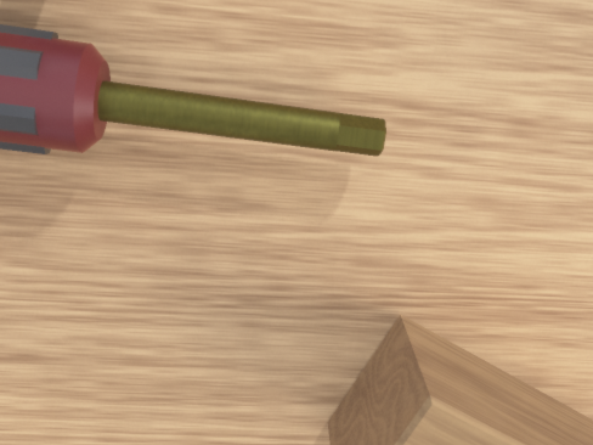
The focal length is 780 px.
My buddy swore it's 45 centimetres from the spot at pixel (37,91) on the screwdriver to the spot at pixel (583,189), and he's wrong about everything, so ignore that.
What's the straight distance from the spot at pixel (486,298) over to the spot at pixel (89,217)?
9.7 centimetres

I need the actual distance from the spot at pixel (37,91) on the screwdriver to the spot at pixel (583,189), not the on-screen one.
12.2 centimetres

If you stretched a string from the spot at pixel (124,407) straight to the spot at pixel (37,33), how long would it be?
9.2 centimetres

